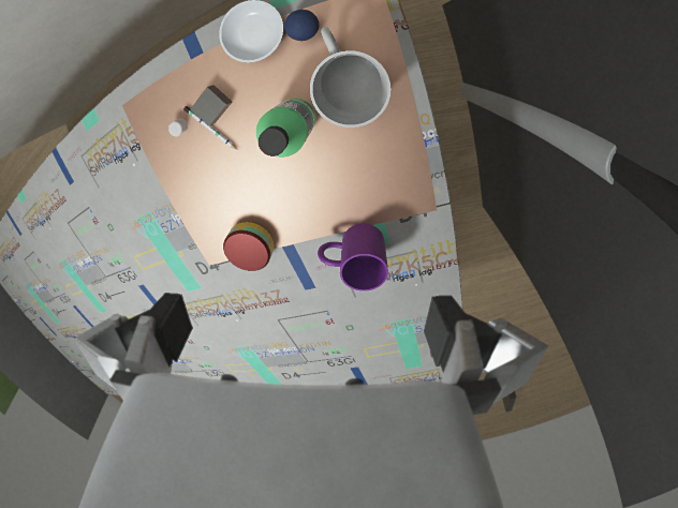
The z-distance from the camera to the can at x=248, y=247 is 486 mm.
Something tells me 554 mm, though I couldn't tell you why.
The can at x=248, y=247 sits 486 mm from the camera.
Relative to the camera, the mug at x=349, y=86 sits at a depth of 360 mm.
